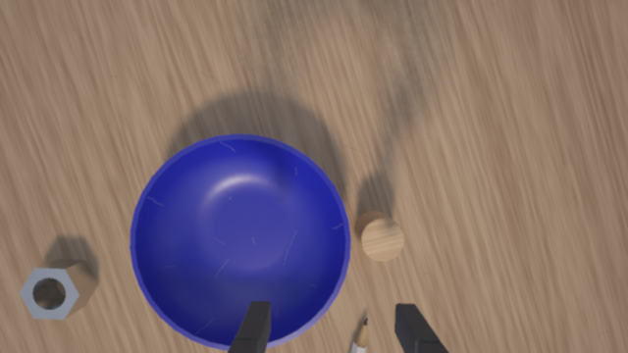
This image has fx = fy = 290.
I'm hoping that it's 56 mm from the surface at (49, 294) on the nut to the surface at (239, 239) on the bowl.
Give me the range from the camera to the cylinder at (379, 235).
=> 169 mm
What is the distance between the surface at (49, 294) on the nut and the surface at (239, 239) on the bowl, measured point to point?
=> 129 mm
